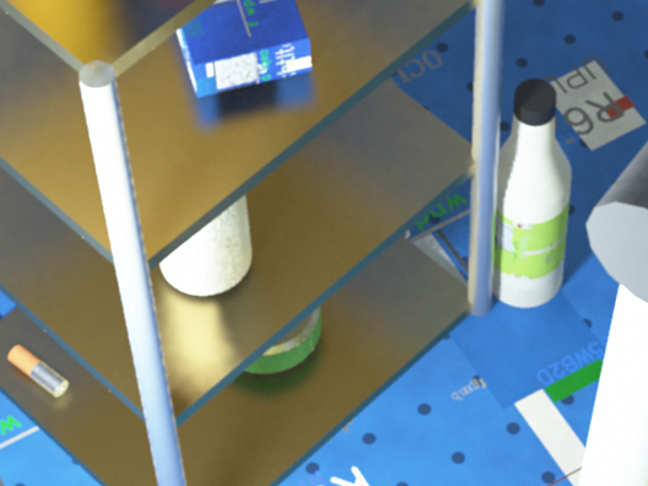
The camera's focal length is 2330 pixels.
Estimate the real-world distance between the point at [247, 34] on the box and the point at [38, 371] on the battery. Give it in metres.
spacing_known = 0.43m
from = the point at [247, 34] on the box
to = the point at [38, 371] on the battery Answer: 0.43m
